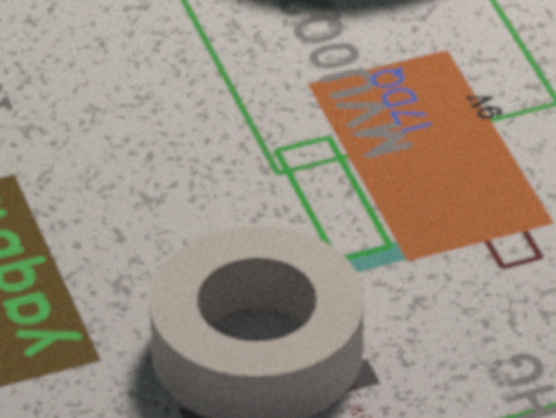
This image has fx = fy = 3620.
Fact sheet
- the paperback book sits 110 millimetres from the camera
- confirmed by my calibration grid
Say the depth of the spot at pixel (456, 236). ~1006 millimetres
